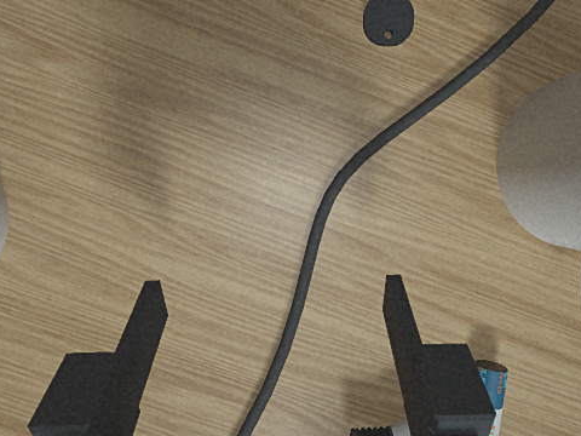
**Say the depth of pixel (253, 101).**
Approx. 20 centimeters

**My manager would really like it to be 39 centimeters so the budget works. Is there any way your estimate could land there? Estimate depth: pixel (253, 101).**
Approx. 20 centimeters

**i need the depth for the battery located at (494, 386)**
Approx. 19 centimeters

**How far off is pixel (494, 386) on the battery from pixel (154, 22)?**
Approx. 22 centimeters

